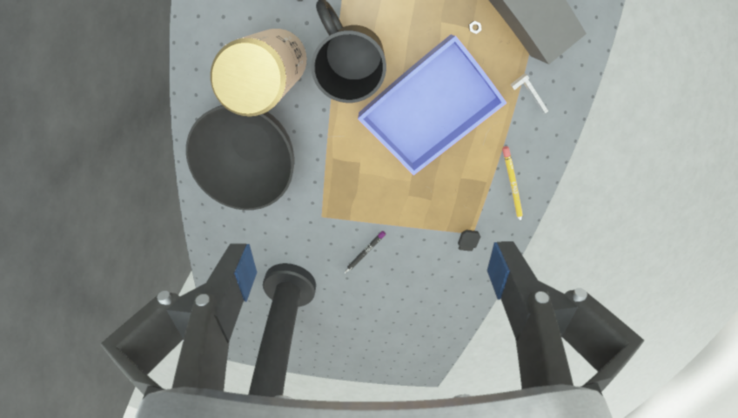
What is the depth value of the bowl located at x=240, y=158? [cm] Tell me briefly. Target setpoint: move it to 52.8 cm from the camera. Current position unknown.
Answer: Approximately 44 cm.
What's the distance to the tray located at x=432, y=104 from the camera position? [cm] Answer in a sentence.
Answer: The tray located at x=432, y=104 sits about 39.8 cm away.
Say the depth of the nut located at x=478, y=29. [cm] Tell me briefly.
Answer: 34.3 cm, roughly.
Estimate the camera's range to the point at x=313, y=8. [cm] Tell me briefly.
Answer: 33.9 cm, roughly.
